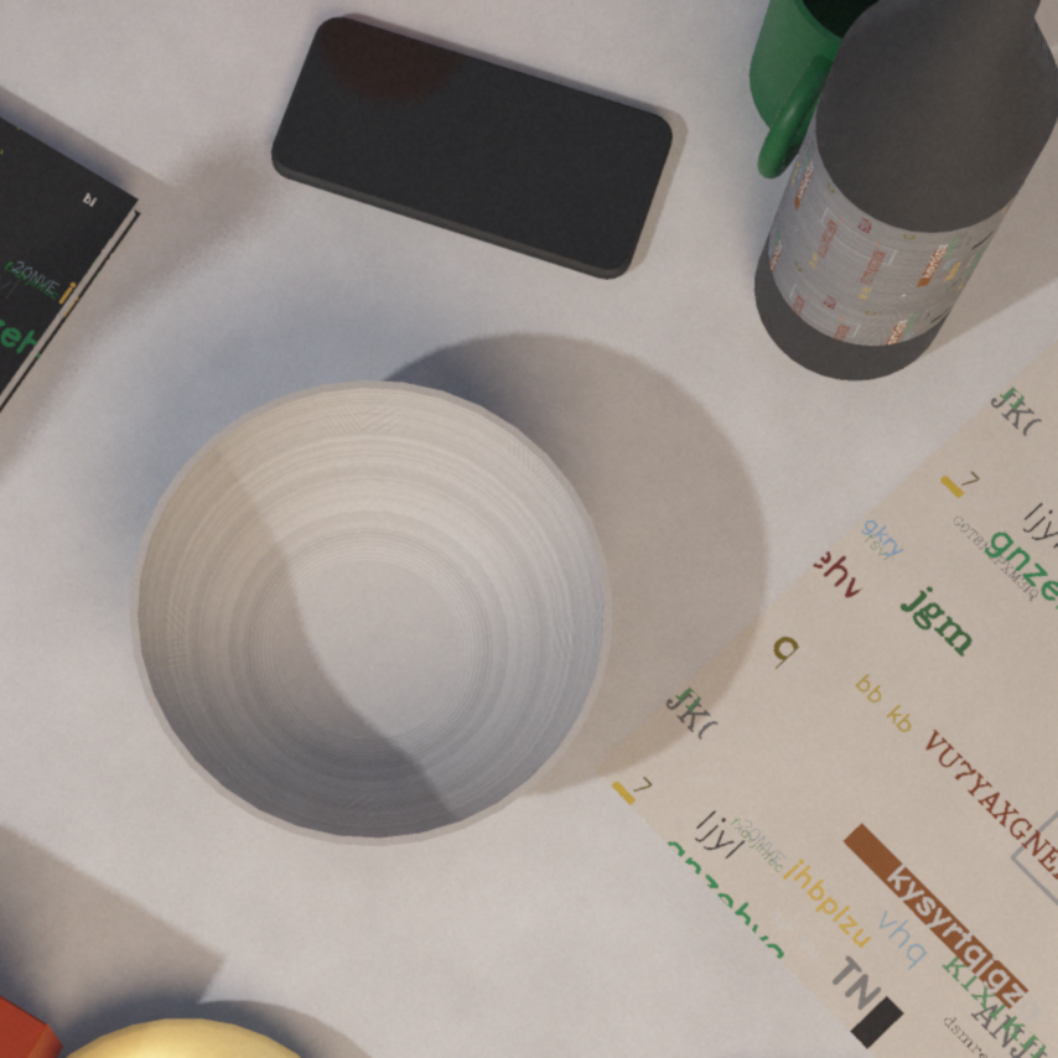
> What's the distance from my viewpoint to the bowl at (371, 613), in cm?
About 111.4 centimetres
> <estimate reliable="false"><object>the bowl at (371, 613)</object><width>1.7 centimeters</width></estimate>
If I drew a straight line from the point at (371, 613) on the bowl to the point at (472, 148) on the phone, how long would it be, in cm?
About 19.6 centimetres
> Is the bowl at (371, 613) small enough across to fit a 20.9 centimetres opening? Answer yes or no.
Yes
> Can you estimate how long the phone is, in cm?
About 15.1 centimetres
